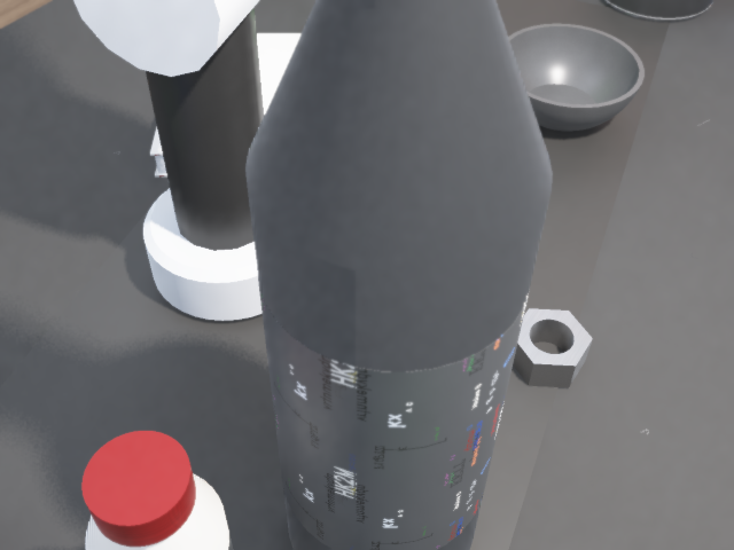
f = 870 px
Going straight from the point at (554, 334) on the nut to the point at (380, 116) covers 254 mm.
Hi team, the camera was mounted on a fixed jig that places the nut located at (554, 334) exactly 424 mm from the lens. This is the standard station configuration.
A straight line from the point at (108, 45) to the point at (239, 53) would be 50 mm long.
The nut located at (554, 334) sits 424 mm from the camera.
